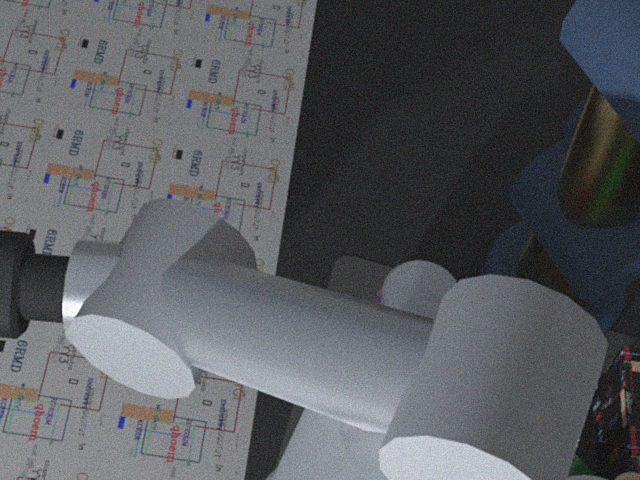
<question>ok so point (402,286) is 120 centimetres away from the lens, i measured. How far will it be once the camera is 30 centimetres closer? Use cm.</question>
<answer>90 centimetres.</answer>
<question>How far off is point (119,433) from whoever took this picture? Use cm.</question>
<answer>206.4 centimetres.</answer>
